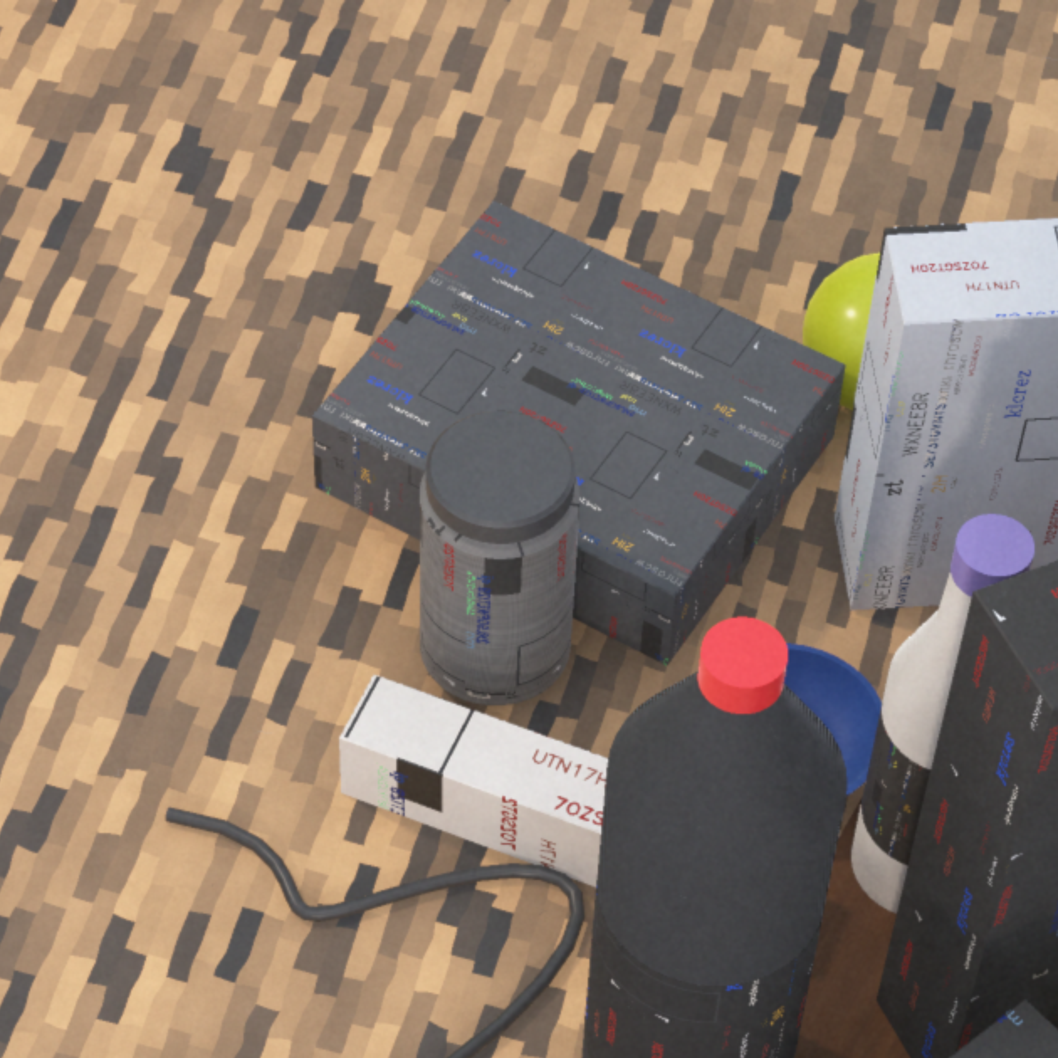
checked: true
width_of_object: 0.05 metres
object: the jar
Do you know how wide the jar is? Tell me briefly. The true width of the jar is 0.05 metres.
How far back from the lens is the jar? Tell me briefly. The scene depth at the jar is 1.04 metres.
